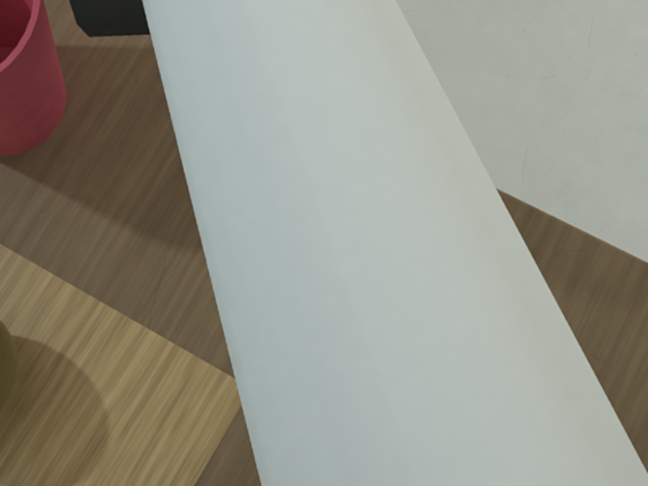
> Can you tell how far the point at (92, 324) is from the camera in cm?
58.3 centimetres
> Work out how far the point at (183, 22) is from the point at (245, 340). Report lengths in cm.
12 centimetres
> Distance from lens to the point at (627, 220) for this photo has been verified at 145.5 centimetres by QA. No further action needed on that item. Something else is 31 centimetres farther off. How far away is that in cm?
176.5 centimetres
